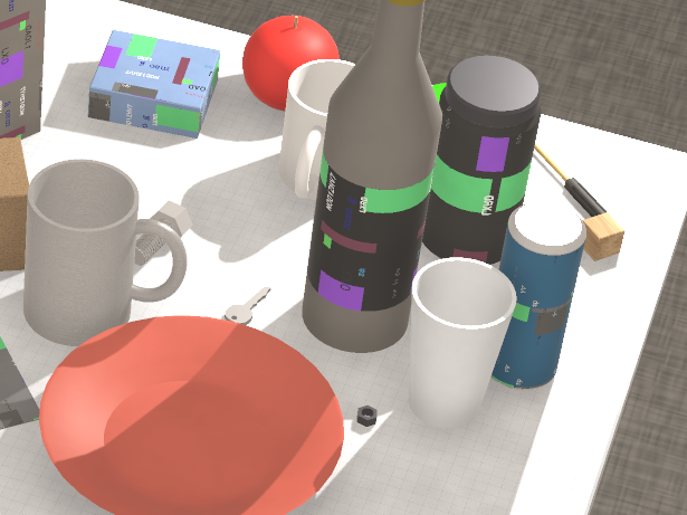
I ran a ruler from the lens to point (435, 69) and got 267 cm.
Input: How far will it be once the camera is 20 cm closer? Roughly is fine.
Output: 247 cm.
